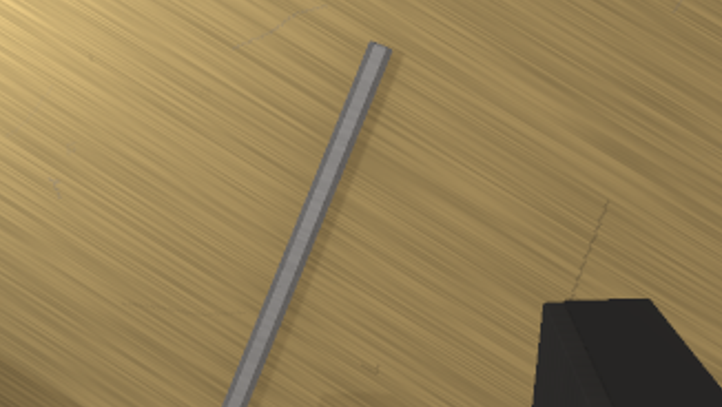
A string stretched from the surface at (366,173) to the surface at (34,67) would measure 56 mm.
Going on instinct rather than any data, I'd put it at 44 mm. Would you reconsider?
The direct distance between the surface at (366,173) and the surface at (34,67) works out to 56 mm.
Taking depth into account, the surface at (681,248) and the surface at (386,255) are 44 mm apart.
